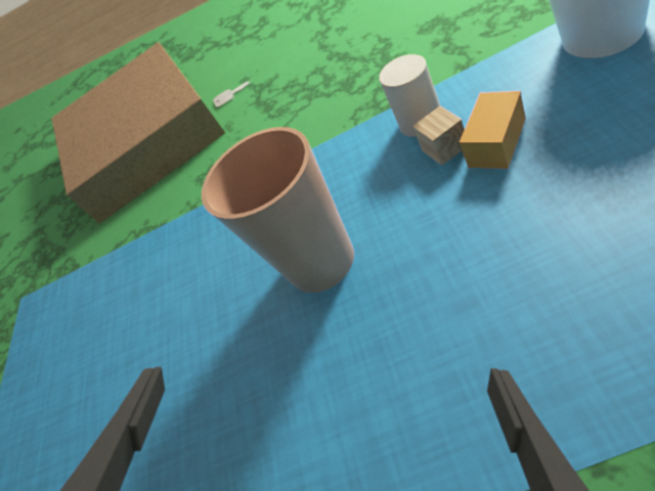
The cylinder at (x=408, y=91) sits 16.2 inches from the camera.
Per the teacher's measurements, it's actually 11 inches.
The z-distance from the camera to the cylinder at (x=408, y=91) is 11 inches.
